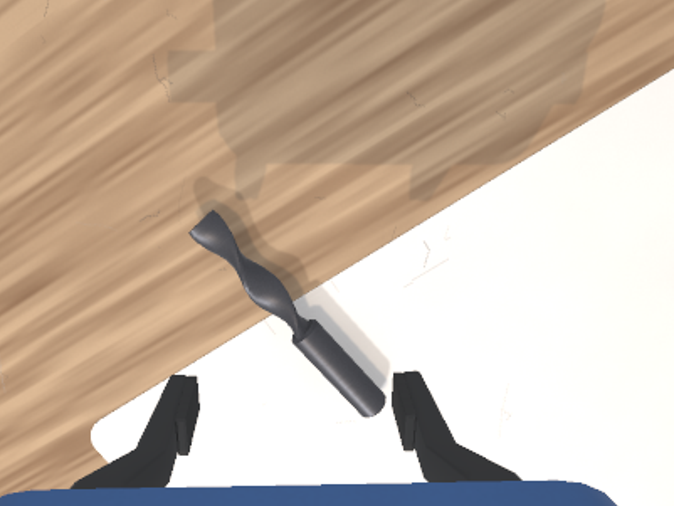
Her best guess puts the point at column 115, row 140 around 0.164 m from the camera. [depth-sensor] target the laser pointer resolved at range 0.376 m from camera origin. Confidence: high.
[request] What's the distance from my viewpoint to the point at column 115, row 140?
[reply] 0.183 m
